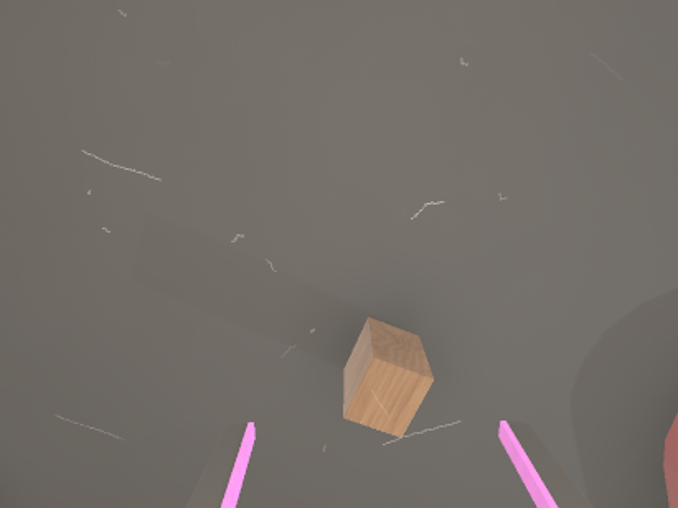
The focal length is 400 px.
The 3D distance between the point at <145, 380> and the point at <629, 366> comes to 22.2 centimeters.
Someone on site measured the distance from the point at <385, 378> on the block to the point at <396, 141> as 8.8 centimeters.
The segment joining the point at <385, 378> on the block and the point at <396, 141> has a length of 8.8 centimeters.
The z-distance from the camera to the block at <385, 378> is 14.2 centimeters.
